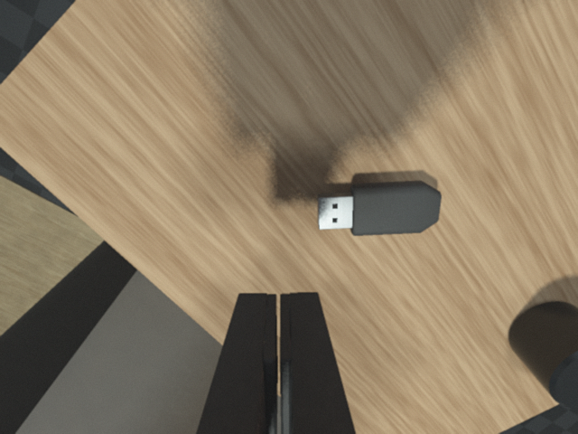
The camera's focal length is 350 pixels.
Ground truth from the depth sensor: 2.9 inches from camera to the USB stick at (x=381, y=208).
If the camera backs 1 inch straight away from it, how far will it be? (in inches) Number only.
3.9
